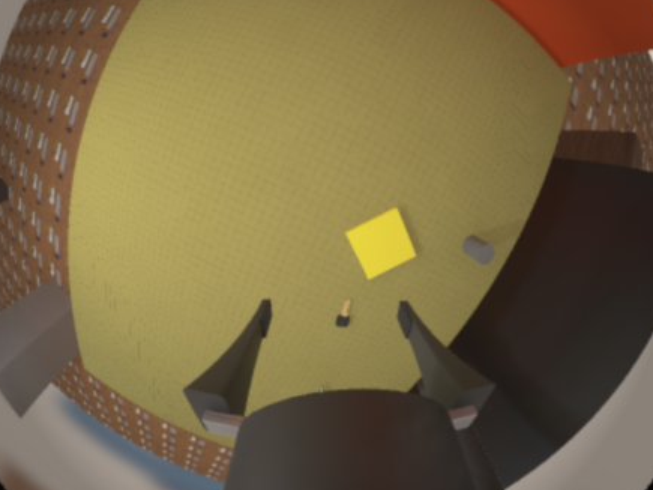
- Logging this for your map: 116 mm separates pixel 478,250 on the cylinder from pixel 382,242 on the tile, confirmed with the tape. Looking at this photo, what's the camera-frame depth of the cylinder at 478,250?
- 259 mm.
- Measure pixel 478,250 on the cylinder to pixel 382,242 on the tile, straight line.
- 116 mm.
